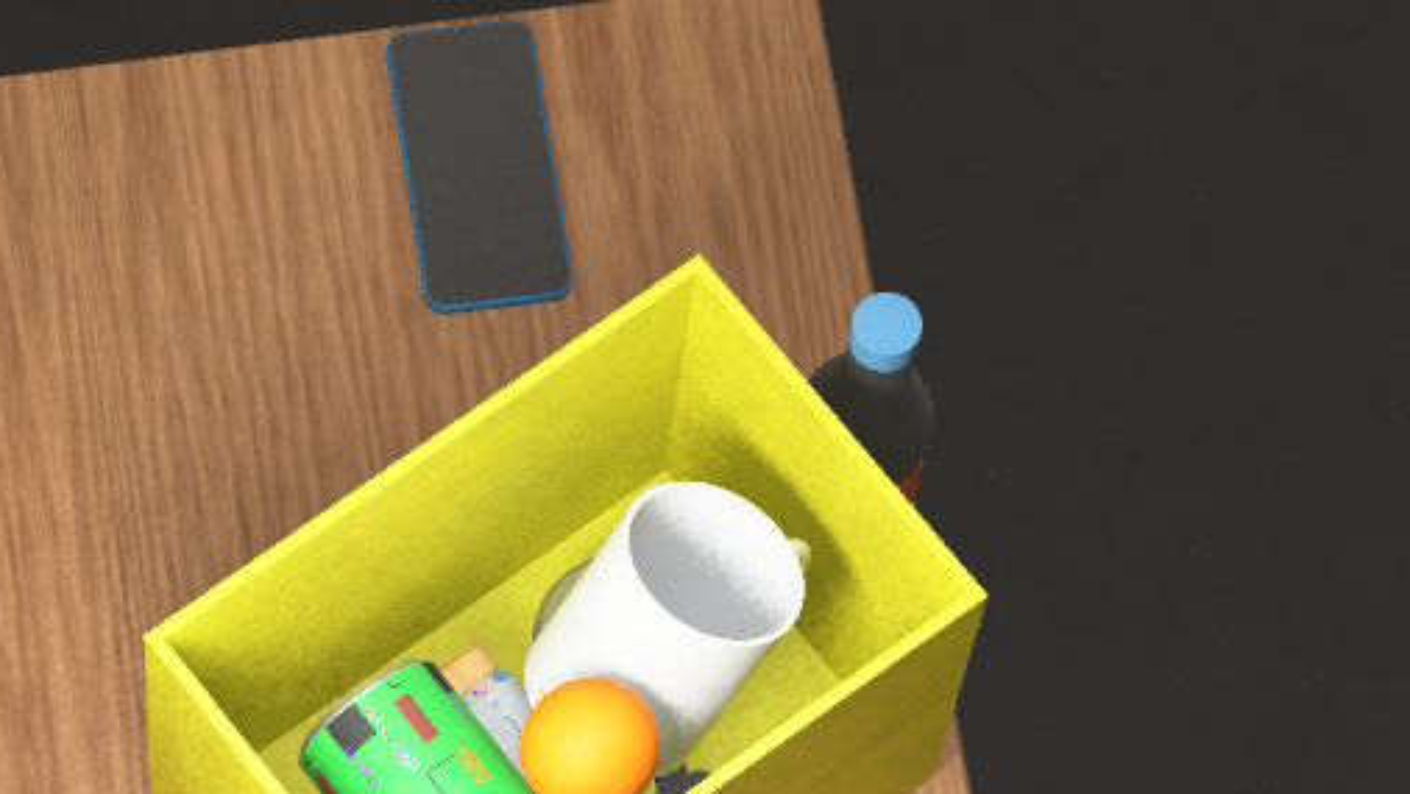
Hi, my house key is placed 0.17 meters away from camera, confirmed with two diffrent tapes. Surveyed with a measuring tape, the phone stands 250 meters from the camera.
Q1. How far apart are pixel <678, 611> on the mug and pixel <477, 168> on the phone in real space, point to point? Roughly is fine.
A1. 0.3 meters.

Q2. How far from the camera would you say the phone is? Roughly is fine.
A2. Roughly 2.9 meters. The 250 meters figure must have the wrong number or unit.

